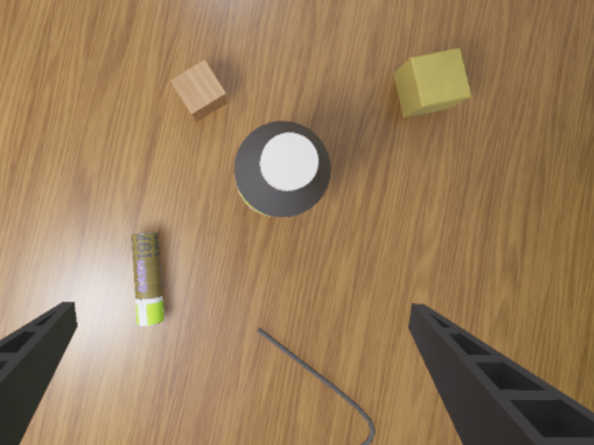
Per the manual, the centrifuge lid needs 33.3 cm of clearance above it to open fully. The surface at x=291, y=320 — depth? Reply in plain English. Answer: Relative to the camera, the surface at x=291, y=320 sits at a depth of 35 cm.
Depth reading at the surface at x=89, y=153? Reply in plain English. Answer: The distance from the camera to the surface at x=89, y=153 is 32.4 cm.
